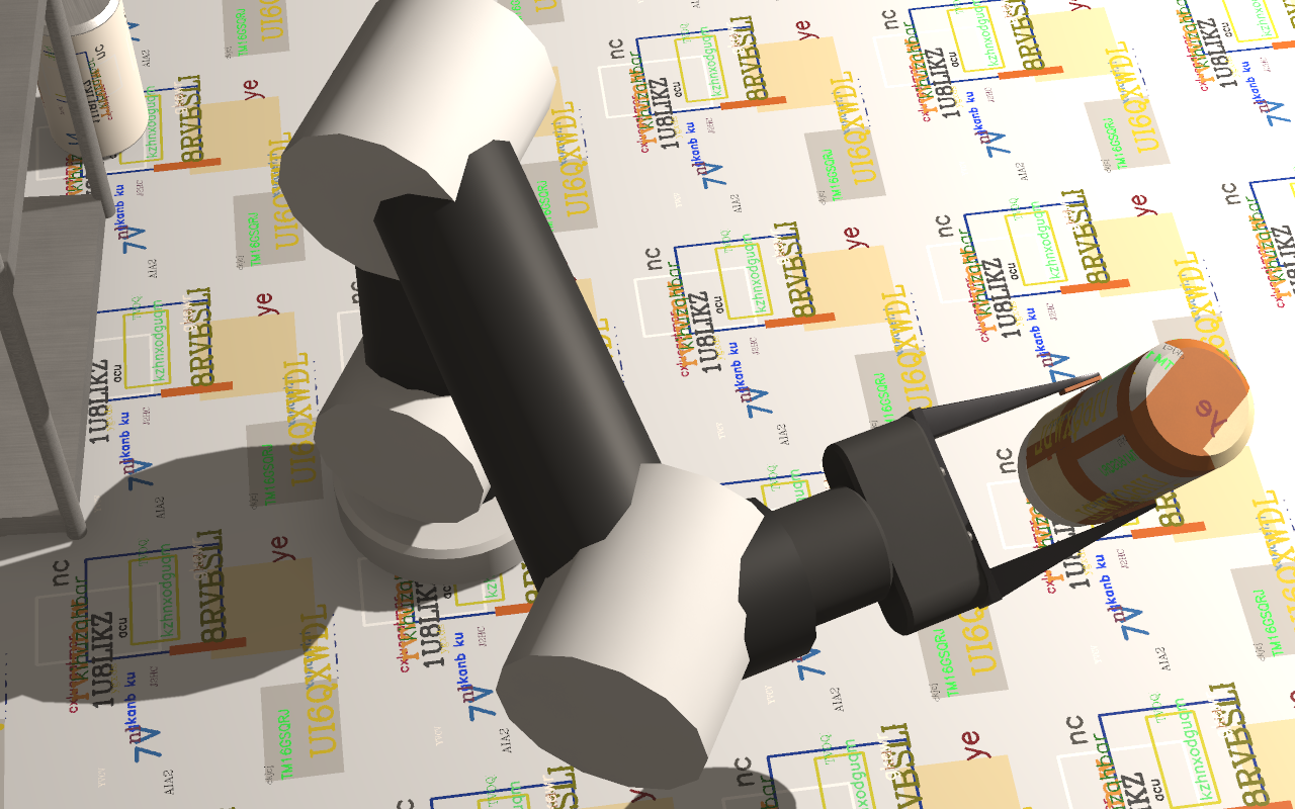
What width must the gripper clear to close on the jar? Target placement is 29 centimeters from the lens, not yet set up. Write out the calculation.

Depth ≈ 134.5 cm
Edge pixels: (1106, 377), (1164, 493)
Size in the image = √((1164 − 1106)² + (493 − 377)²) = 130 px
Focal length ≈ 2760 px
Actual size = depth × size in the image ÷ focal length = 134.5 × 130 ÷ 2760 = 6.3 cm
